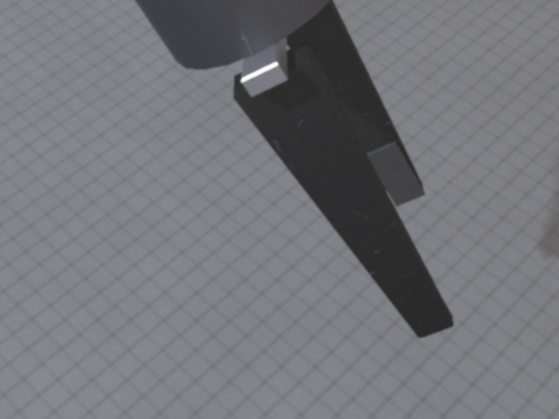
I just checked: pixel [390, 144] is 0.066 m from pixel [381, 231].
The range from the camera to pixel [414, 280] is 0.267 m.
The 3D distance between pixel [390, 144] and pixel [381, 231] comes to 0.066 m.
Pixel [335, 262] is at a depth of 0.391 m.
